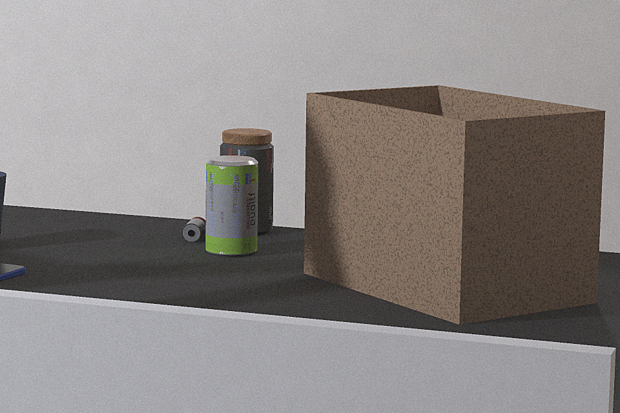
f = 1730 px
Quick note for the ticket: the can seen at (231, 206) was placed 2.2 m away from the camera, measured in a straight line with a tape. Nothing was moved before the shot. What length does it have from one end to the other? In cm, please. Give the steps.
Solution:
Distance ≈ 220.0 cm (as stated)
Opposite edges: (231, 257), (232, 155)
Span in the image = √((232 − 231)² + (257 − 155)²) = 102 px
True span = distance × span in the image ÷ focal length = 220.0 × 102 ÷ 1730 = 13.0 cm
